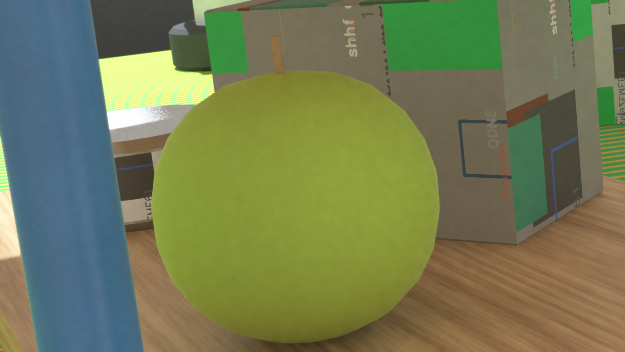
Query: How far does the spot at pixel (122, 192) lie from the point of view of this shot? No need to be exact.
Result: The camera is 19 in from the spot at pixel (122, 192).
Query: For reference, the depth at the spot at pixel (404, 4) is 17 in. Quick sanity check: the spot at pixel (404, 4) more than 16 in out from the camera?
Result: yes
